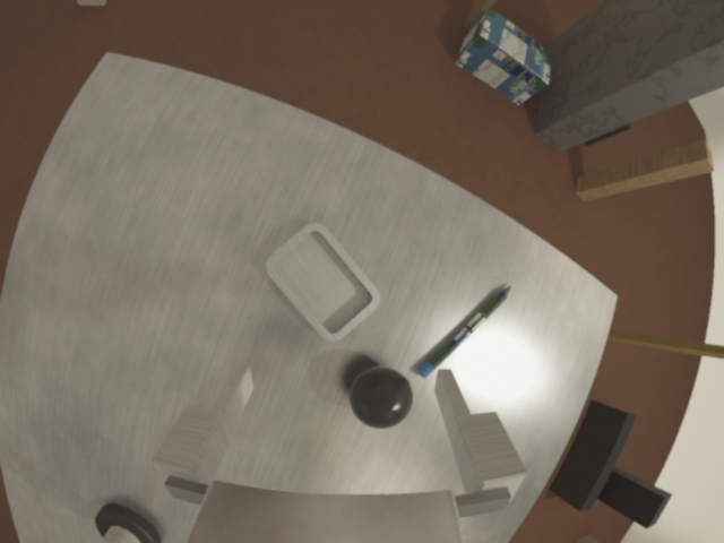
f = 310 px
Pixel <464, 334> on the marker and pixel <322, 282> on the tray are 150 mm apart.
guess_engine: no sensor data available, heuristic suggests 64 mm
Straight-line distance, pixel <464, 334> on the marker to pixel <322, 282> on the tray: 150 mm.
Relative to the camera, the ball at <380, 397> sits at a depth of 236 mm.
